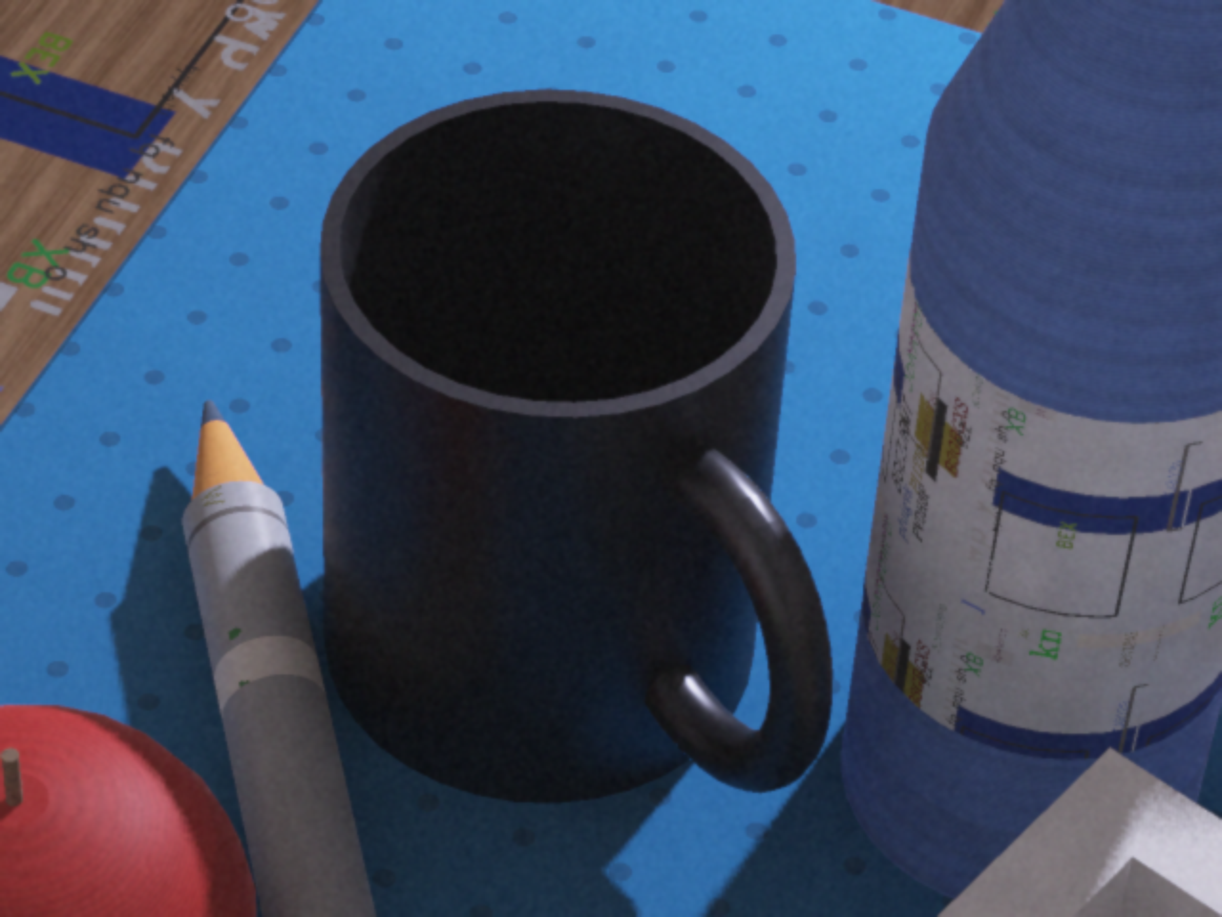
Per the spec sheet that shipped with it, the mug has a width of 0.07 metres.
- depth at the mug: 0.57 metres
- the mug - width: 0.07 metres
